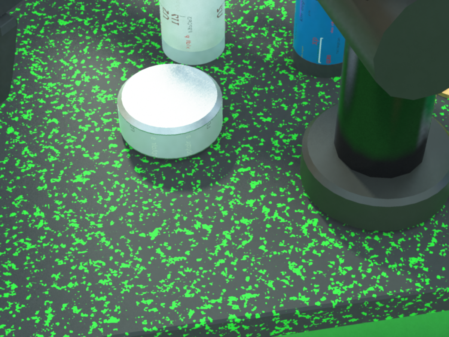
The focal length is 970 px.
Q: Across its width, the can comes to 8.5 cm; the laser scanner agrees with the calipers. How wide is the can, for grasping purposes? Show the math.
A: Actual size ≈ 8.5 cm, as given
So the width is 8.5 cm.
